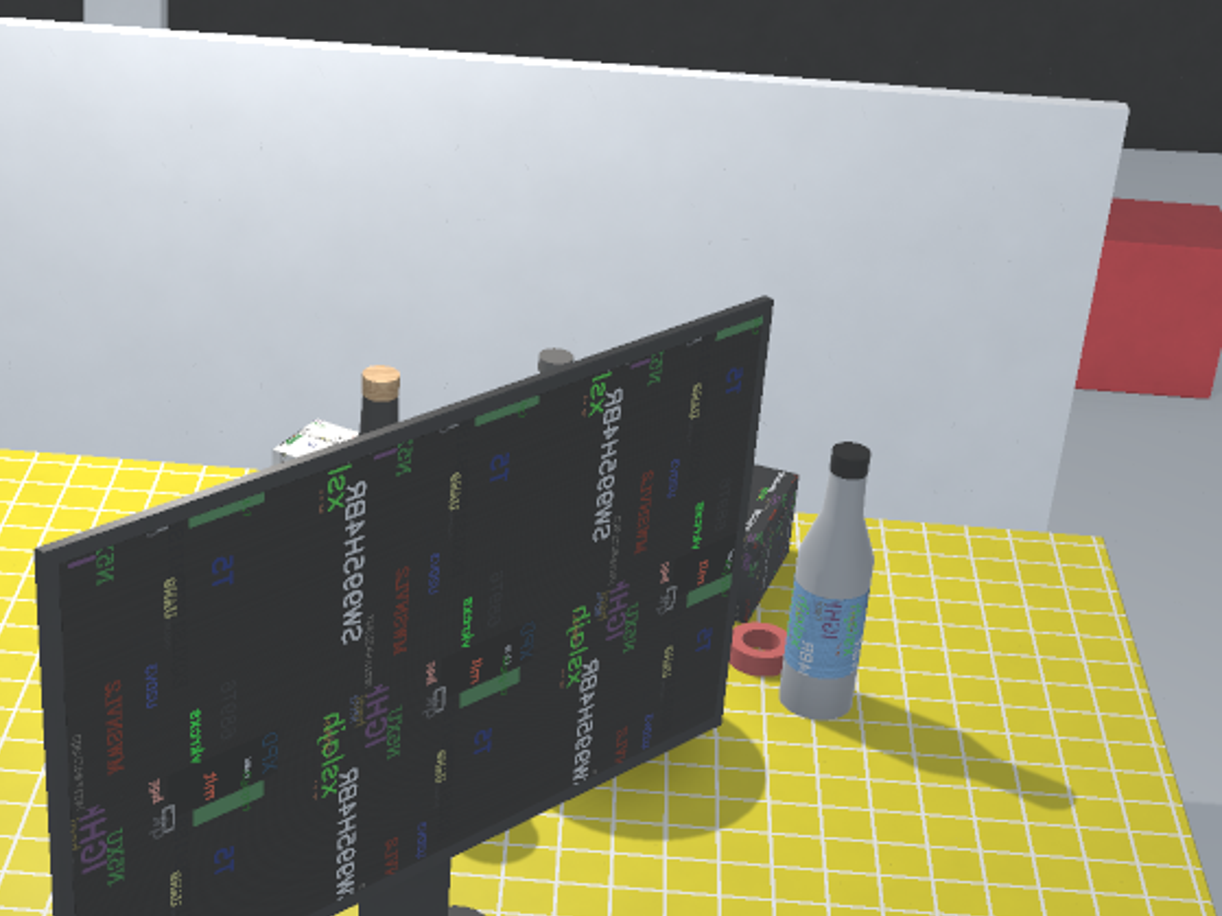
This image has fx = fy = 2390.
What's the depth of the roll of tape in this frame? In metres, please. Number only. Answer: 2.01
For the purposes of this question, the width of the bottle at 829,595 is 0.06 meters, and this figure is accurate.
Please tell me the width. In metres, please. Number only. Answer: 0.06
